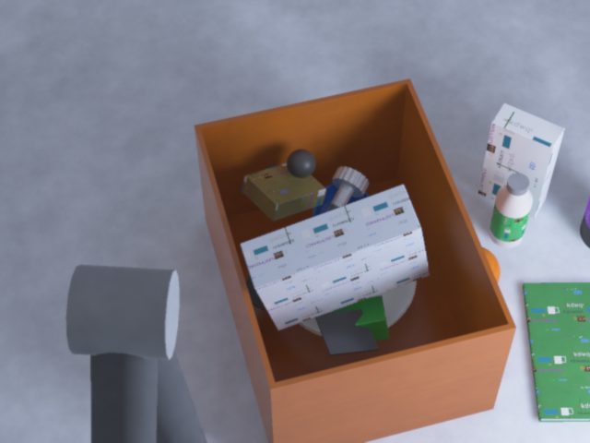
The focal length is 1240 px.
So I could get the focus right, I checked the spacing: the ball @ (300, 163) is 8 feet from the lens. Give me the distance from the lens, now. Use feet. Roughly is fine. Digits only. 8
